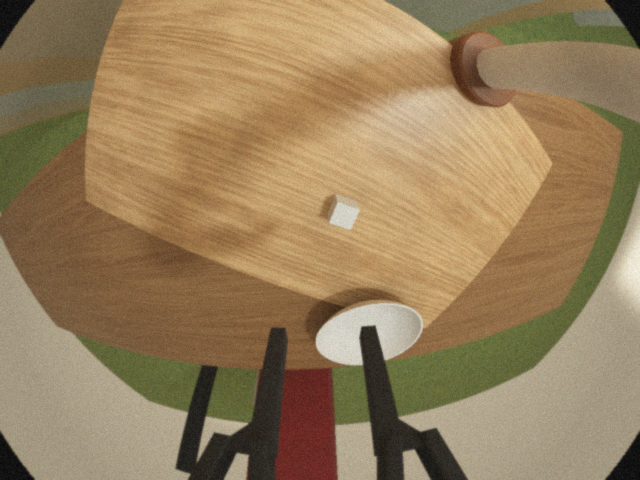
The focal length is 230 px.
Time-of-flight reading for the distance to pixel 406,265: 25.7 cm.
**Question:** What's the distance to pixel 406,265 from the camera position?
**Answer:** 25.7 cm.

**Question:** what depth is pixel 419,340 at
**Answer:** 34.6 cm.

